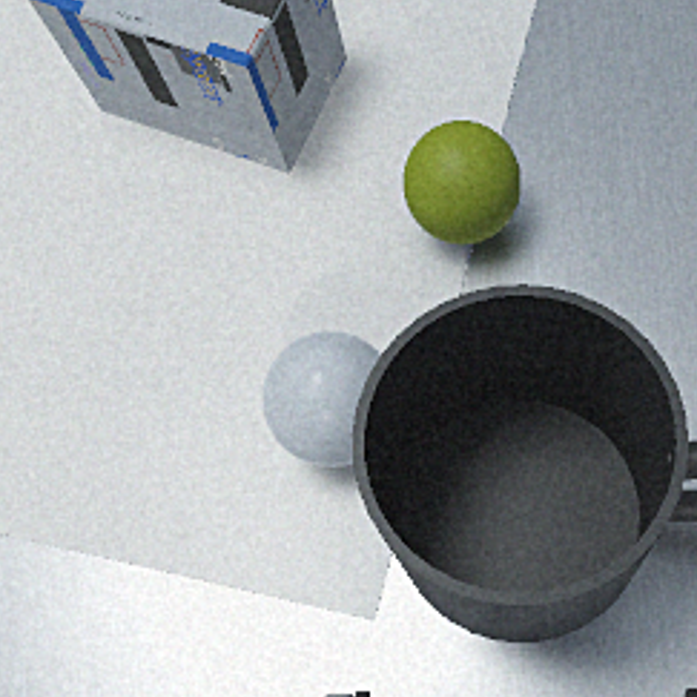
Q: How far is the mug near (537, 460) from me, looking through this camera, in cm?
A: Around 31.1 centimetres.
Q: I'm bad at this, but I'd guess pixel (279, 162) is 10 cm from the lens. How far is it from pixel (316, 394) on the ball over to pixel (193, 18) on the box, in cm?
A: Estimated: 12.6 centimetres.
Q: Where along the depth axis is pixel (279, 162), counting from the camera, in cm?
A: Somewhere near 36.8 centimetres.
